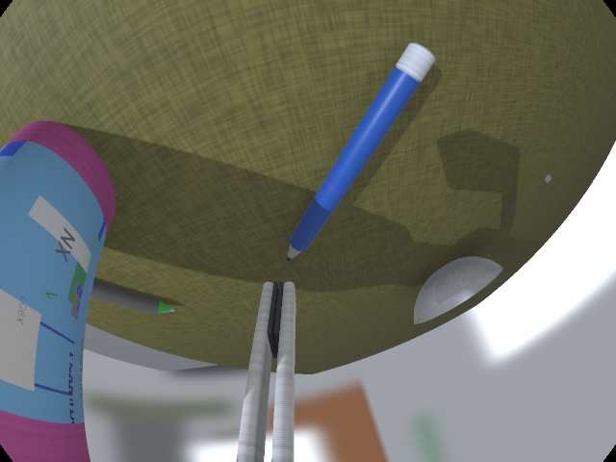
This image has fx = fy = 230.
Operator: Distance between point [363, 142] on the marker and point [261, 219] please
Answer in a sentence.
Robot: Between point [363, 142] on the marker and point [261, 219], the distance is 6.1cm.
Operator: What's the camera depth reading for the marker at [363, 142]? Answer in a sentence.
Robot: Seen from the camera, the marker at [363, 142] lies at a depth of 8.2cm.
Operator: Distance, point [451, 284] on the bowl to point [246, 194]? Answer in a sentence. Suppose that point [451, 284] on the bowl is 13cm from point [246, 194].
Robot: From point [451, 284] on the bowl to point [246, 194] it is 13cm.
